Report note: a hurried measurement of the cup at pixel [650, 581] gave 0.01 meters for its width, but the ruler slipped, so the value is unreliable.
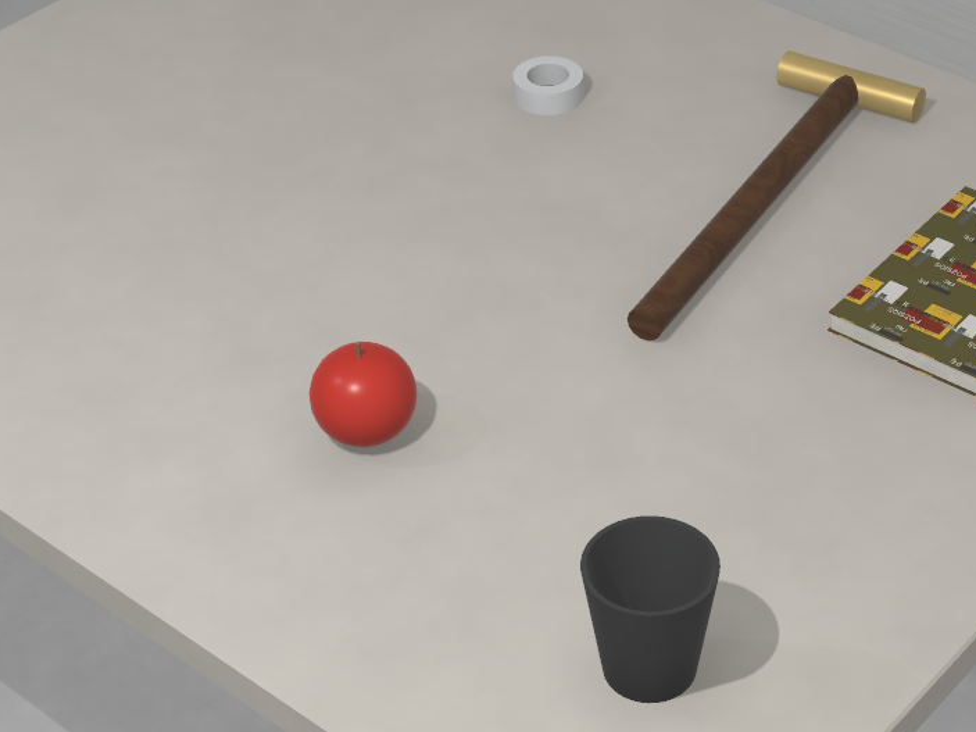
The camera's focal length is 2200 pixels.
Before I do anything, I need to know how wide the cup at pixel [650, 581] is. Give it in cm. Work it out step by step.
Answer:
Distance ~ 115.5 cm
Opposite edges: (592, 621), (714, 594)
Apparent size = sqrt((714 - 592)**2 + (621 - 594)**2) = 125 px
Actual size = distance * apparent size / focal length = 115.5 * 125 / 2200 = 6.6 cm
